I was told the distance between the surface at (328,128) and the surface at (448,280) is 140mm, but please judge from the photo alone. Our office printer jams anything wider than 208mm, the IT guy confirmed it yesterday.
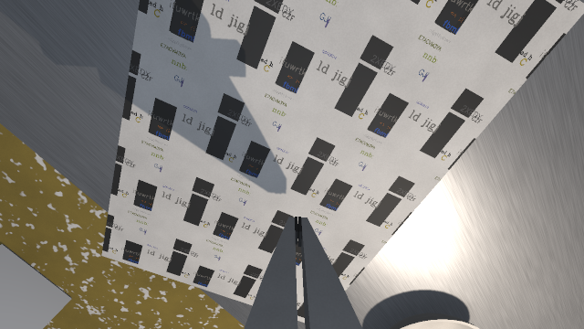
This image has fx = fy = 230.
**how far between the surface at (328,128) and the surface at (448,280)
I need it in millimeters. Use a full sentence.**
As the crow flies, the surface at (328,128) to the surface at (448,280) is 175mm.

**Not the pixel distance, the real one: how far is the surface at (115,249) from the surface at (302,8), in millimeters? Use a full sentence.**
From the surface at (115,249) to the surface at (302,8) it is 232mm.

